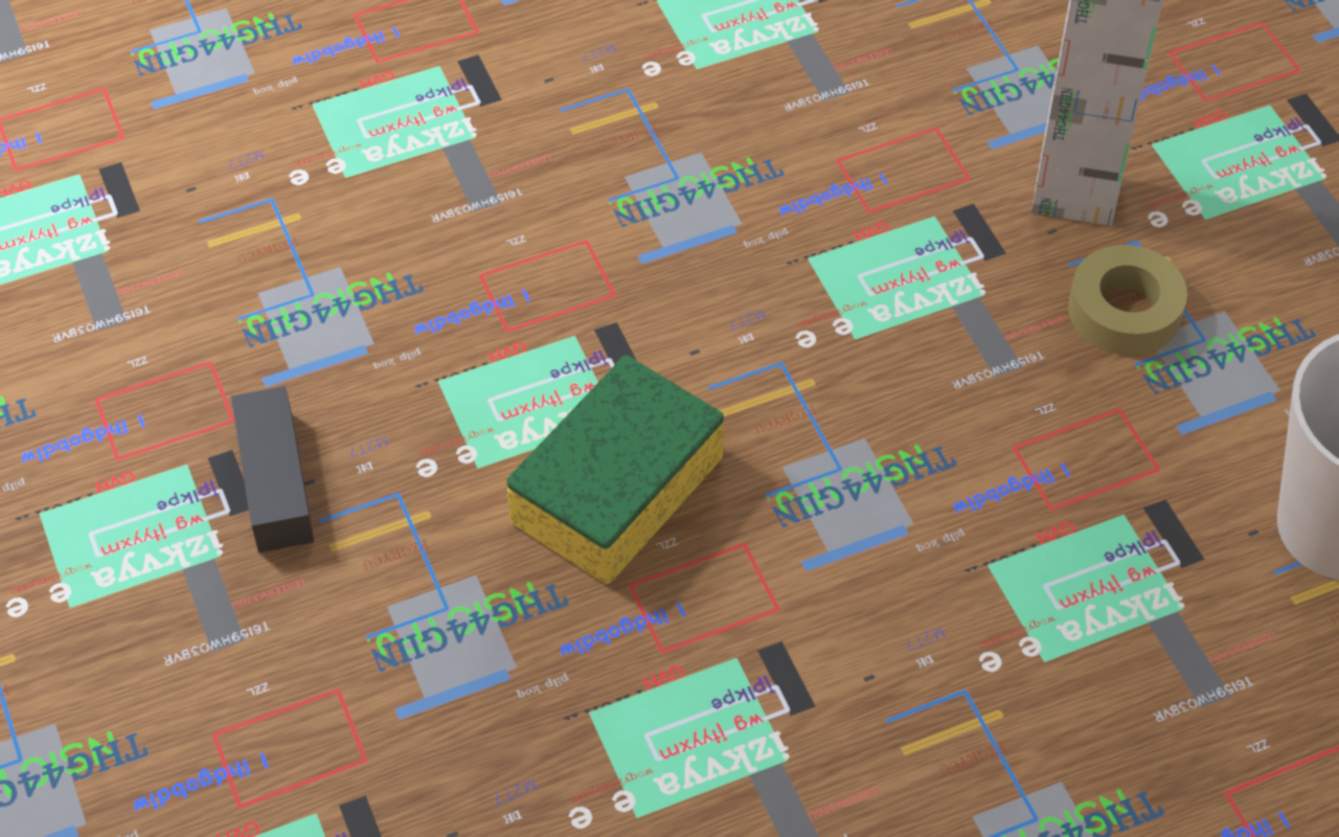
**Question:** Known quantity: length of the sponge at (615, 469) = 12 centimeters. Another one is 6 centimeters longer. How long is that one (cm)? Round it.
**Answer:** 18 centimeters

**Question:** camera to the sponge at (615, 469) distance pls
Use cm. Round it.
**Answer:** 137 centimeters

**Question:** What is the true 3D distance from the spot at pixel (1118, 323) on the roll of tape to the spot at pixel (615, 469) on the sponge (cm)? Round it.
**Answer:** 32 centimeters

